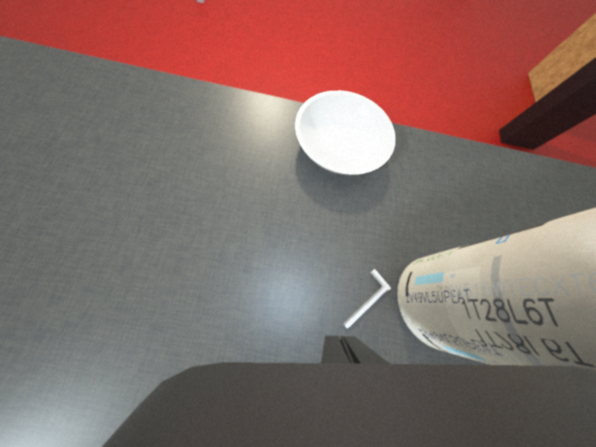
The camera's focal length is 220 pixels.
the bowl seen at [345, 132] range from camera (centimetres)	21
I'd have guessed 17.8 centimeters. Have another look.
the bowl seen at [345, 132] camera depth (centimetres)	21
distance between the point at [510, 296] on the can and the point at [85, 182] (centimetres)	26.6
